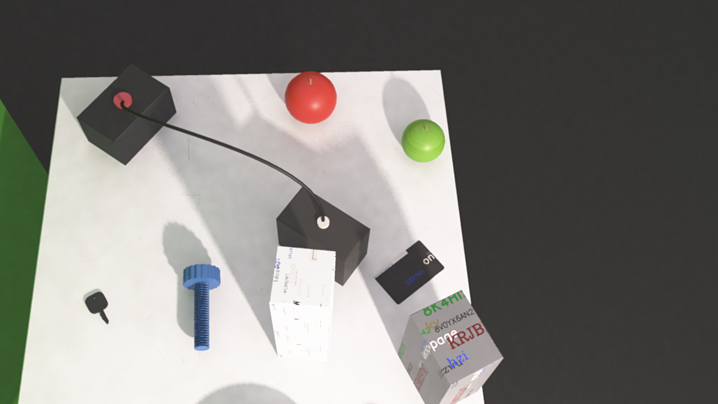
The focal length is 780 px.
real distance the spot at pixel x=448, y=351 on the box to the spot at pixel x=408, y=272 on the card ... 22.2 cm
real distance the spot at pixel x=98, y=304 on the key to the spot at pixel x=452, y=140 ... 116.8 cm
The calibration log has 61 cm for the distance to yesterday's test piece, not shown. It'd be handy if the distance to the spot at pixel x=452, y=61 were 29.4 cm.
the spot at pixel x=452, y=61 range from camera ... 210.4 cm
